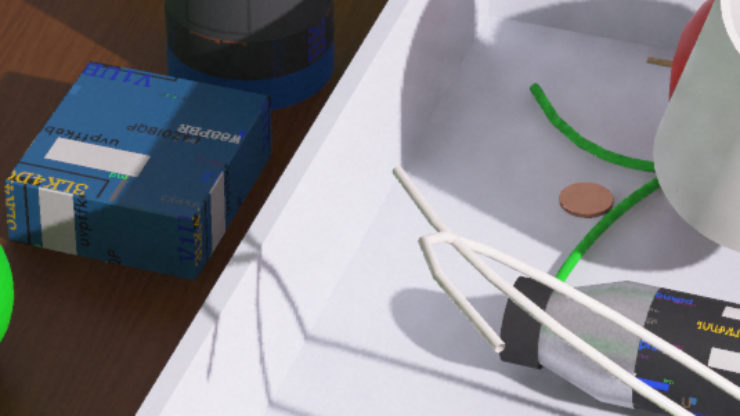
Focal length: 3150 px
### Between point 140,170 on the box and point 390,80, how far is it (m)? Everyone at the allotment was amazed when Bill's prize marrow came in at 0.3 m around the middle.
The distance is about 0.096 m.

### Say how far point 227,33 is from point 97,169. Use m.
I'd say 0.089 m.

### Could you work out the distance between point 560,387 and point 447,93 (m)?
approx 0.178 m

